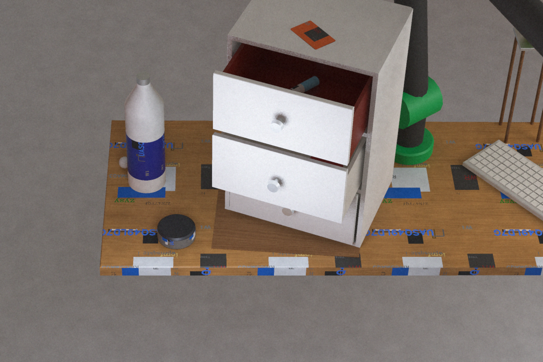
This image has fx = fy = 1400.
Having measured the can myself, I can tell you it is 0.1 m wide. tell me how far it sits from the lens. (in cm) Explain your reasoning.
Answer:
Physical span ≈ 10.0 cm (your figure)
Edges: (157, 231), (195, 231)
Span in the image = 195 − 157 = 38 px
Depth = focal length × physical span ÷ span in the image = 1400 × 10.0 ÷ 38 = 368.4 cm
